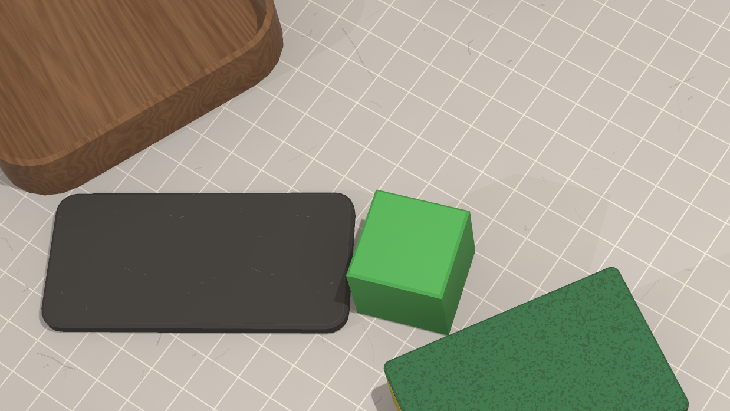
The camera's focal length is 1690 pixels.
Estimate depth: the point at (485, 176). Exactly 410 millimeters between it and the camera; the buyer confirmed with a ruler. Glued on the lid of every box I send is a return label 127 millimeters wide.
410 millimeters, as you mentioned.
